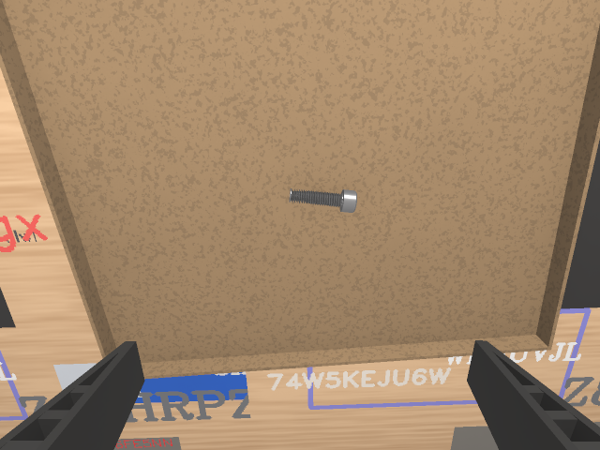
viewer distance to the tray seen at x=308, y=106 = 18.2 cm
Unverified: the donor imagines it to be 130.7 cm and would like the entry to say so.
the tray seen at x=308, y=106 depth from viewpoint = 18.2 cm
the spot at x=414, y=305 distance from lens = 22.7 cm
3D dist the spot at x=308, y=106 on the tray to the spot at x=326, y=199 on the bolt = 4.9 cm
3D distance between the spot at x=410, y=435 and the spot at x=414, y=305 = 12.2 cm
